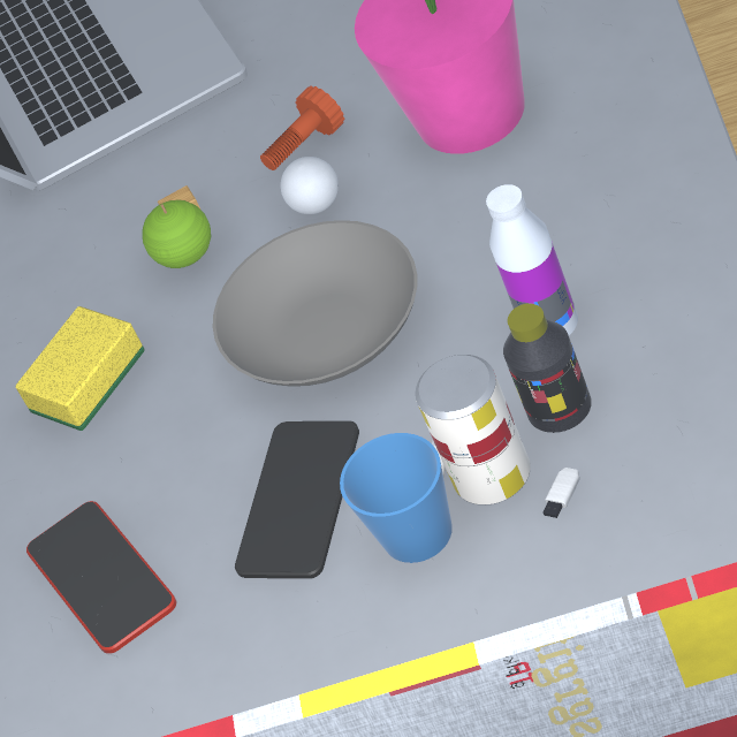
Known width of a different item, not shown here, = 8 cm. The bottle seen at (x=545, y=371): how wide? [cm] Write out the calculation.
Distance from the camera ≈ 218.0 cm
Edge pixels: (512, 379), (575, 356)
Apparent size = √((575 - 512)² + (379 - 356)²) = 67 px
Focal length ≈ 2690 px
True size = distance from the camera × apparent size / focal length = 218.0 × 67 / 2690 = 5.4 cm
